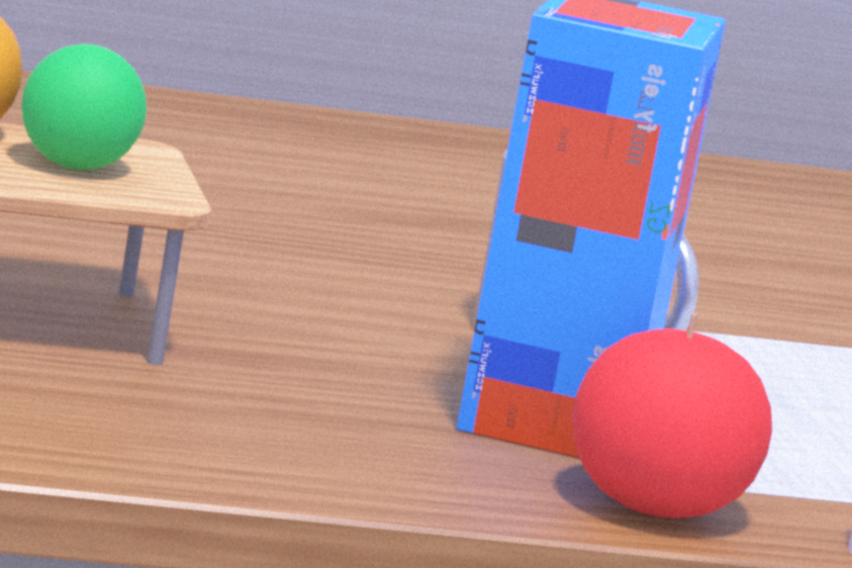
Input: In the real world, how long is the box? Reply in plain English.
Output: I'd say 20 cm.
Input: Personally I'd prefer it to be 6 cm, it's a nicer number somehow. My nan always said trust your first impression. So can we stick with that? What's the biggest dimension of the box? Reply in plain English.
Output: Around 20 cm, longest side.
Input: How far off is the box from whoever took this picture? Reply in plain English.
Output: Looks like 151 cm.
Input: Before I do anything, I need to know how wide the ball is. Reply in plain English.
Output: Around 6 cm across.
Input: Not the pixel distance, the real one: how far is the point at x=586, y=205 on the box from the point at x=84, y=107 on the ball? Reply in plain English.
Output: Around 23 cm.
